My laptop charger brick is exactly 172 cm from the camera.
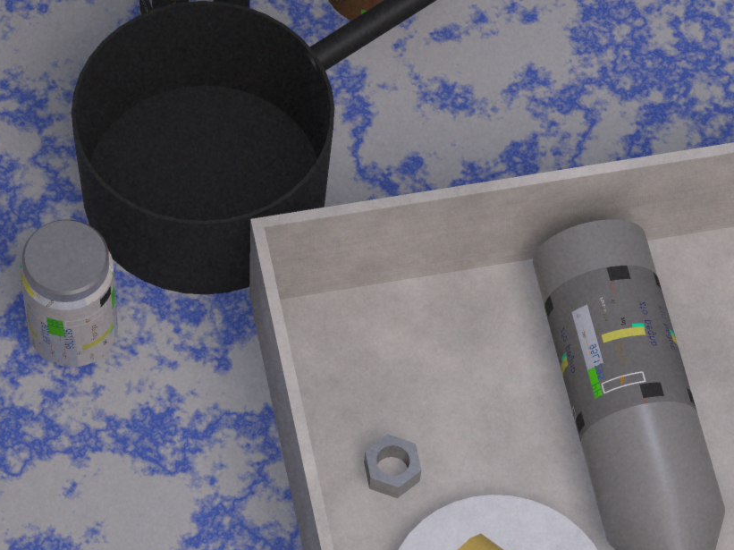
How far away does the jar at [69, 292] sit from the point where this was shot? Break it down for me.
Actual span ≈ 6.8 cm
Endpoints: (24, 296), (114, 289)
Apparent span = sqrt((114 - 24)^2 + (296 - 289)^2) = 90 px
Focal length ≈ 2700 px
Depth = focal length * actual span / apparent span = 2700 * 6.8 / 90 = 204.0 cm
